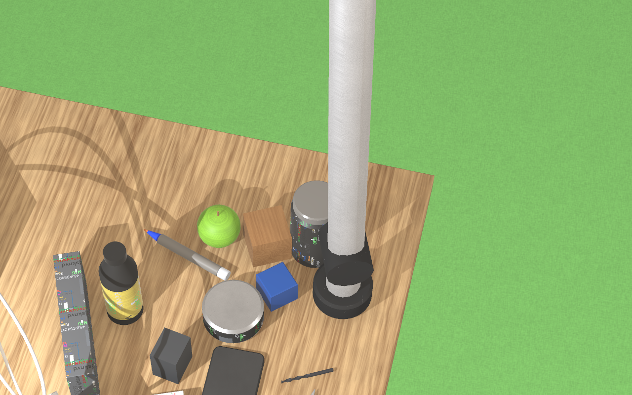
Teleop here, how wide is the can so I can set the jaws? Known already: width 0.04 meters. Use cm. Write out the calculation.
True span = 4.0 cm (given)
No estimate is needed, so the answer is 4.0 cm.
